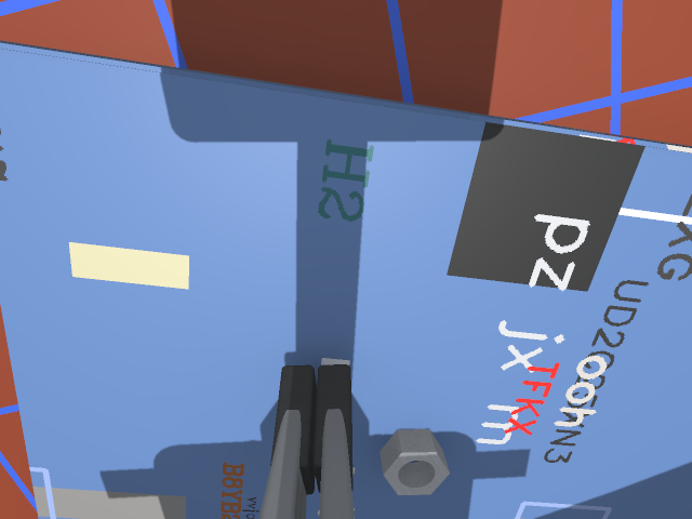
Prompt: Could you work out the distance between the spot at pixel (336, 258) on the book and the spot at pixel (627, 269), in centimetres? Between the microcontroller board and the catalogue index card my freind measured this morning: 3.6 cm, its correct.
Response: Around 7.2 cm.

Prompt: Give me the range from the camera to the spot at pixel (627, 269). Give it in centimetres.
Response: Around 10.9 cm.

